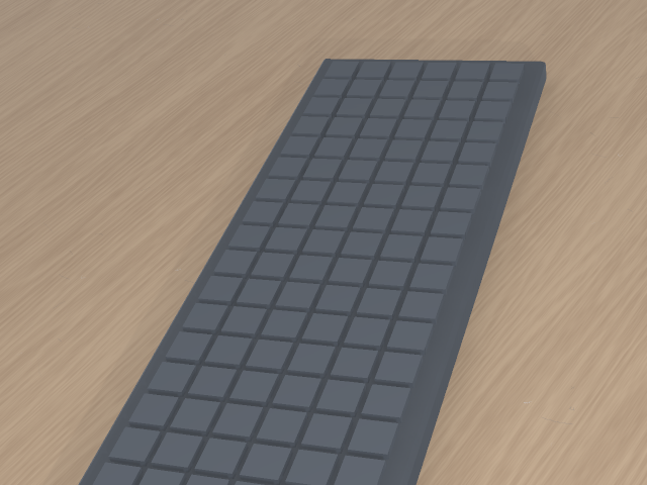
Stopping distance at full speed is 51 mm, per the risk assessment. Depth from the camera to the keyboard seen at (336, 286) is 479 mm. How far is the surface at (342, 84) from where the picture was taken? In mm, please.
599
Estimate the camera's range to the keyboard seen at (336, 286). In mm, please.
479
